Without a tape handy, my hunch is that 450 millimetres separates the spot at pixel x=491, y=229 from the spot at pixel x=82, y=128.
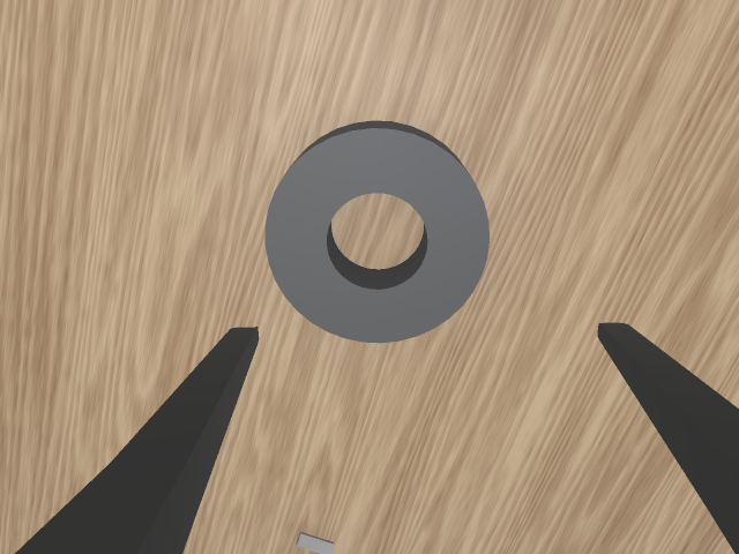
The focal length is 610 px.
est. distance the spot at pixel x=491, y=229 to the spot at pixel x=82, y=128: 140 millimetres.
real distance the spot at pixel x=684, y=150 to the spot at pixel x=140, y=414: 220 millimetres.
